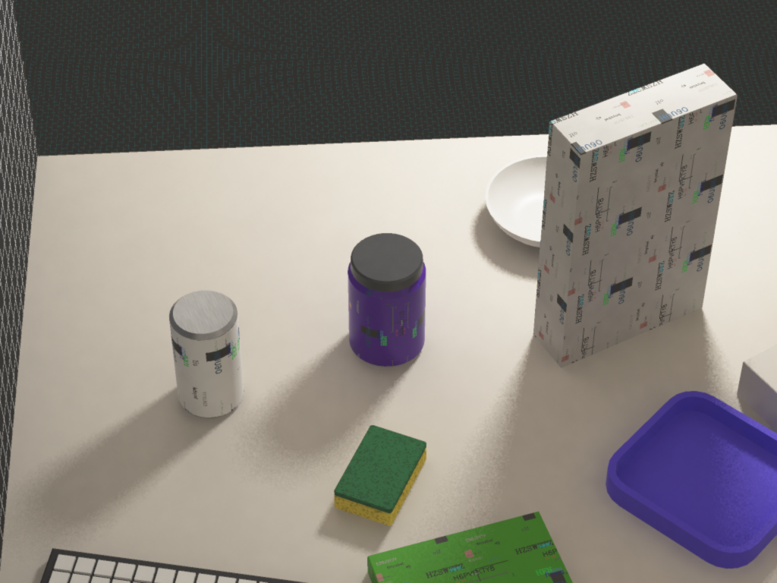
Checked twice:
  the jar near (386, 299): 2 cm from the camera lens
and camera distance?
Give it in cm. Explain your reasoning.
2 cm can't be right, so I'll go by the picture.
Real size: about 13.8 cm
Opposite edges: (386, 233), (386, 366)
Size in pixels = 366 - 233 = 133 px
Focal length: about 1970 px
Distance from the camera = focal length * real size / size in pixels = 1970 * 13.8 / 133 = 204.4 cm
